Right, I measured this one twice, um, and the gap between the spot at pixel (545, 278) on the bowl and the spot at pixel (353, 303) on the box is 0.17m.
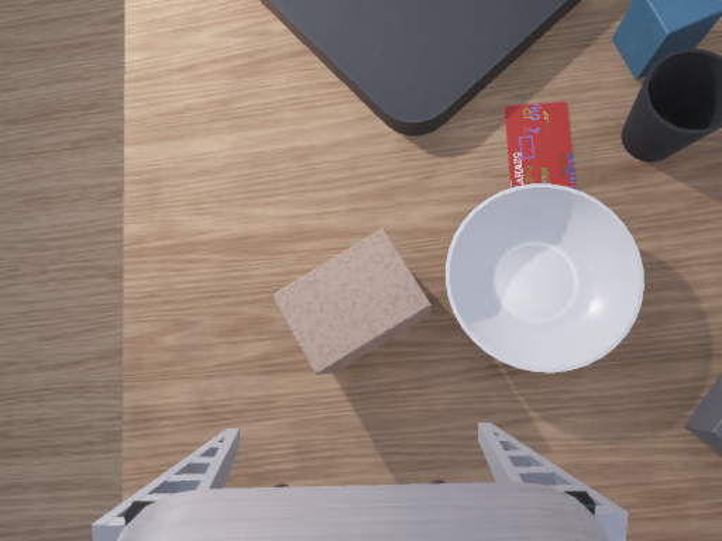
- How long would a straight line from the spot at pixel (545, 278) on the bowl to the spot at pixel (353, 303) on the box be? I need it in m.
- 0.17m
